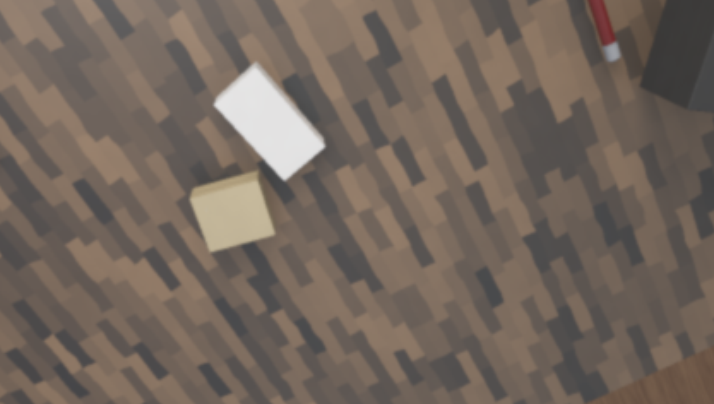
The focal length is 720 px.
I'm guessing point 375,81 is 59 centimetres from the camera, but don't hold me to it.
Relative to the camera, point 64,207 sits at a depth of 44 centimetres.
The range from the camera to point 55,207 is 44 centimetres.
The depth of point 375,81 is 43 centimetres.
